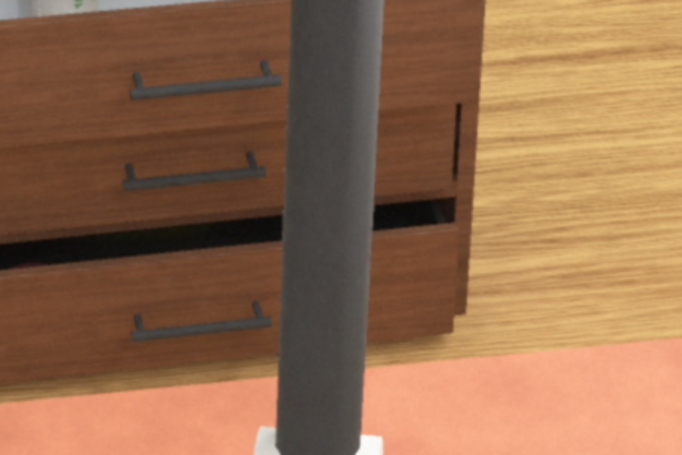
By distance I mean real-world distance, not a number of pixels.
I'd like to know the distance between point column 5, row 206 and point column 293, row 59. about 1.41 m
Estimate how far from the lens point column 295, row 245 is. about 1.61 m
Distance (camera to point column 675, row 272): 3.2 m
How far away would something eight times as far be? 25.6 m
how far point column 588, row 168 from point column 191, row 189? about 0.57 m
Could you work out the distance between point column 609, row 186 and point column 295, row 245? about 1.75 m
